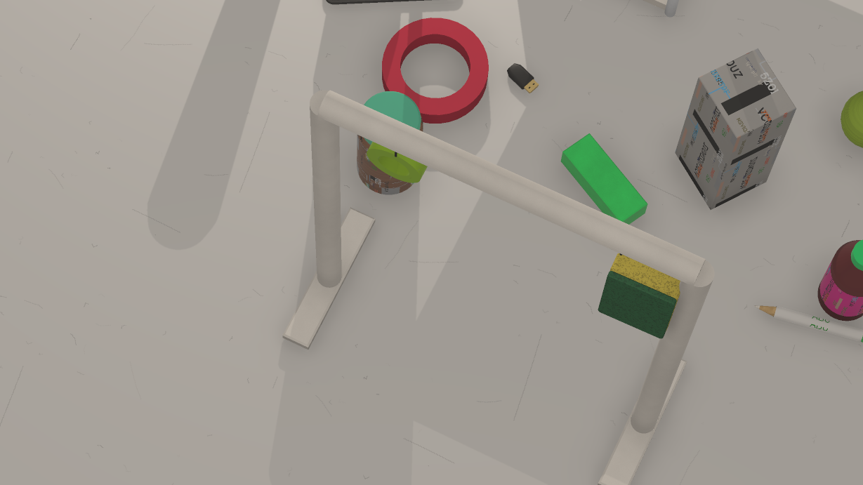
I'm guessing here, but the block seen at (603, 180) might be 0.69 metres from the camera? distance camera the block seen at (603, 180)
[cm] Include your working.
True span ≈ 4.2 cm
Edges: (588, 194), (619, 169)
Span in pixels = √((619 − 588)² + (194 − 169)²) = 40 px
Focal length ≈ 2530 px
Depth = focal length × true span ÷ span in pixels = 2530 × 4.2 ÷ 40 = 265.6 cm
